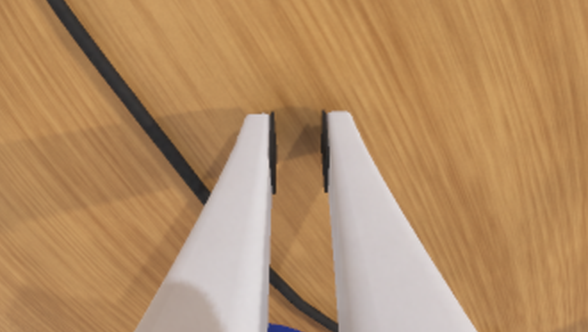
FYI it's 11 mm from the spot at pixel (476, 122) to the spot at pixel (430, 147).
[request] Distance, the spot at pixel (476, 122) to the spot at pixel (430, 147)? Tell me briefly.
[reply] Straight-line distance, the spot at pixel (476, 122) to the spot at pixel (430, 147): 11 mm.
